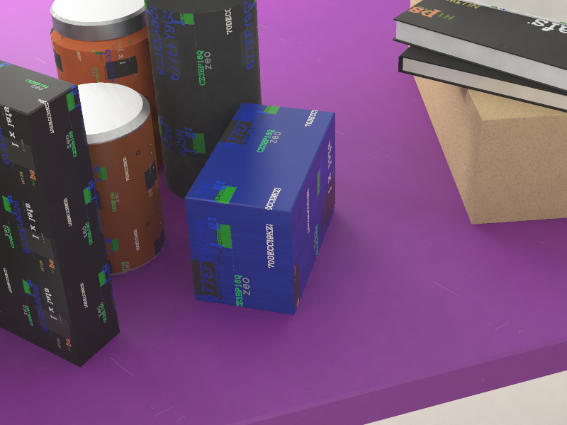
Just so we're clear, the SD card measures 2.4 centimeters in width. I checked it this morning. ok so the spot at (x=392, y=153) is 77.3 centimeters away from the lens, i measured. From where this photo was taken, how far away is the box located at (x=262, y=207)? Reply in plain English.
The depth at the box located at (x=262, y=207) is 57.9 centimeters.
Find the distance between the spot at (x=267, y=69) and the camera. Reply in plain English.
The spot at (x=267, y=69) is at a depth of 89.2 centimeters.
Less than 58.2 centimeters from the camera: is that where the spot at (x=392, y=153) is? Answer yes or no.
no
